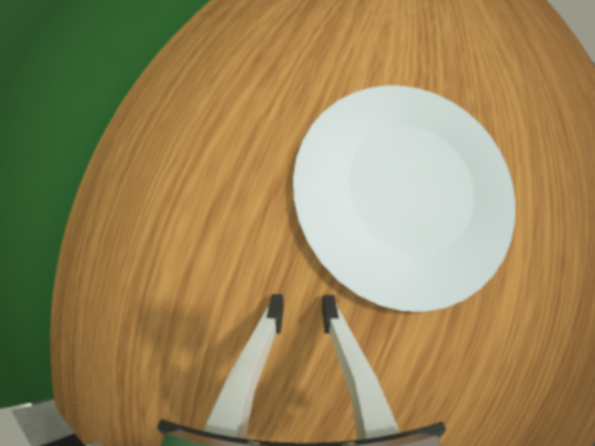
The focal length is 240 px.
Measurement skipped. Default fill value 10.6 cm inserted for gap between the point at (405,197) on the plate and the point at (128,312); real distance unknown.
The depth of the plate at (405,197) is 19 cm.
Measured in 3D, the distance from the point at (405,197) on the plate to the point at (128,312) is 31.8 cm.
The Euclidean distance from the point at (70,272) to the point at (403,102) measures 50.9 cm.
